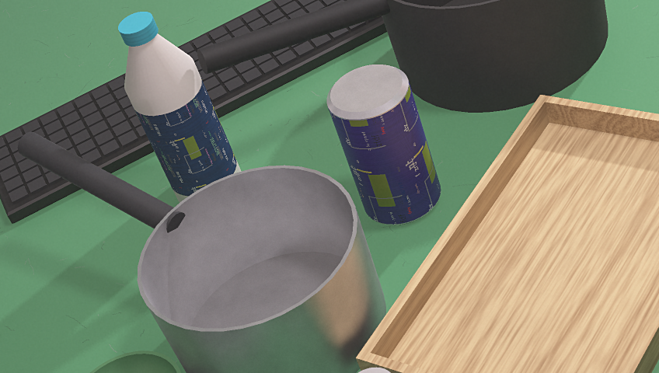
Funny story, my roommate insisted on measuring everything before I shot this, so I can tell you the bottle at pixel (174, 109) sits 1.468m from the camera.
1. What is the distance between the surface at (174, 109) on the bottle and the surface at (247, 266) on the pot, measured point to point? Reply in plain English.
0.192m
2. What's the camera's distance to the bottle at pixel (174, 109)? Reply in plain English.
No need to estimate: it's 1.468m.
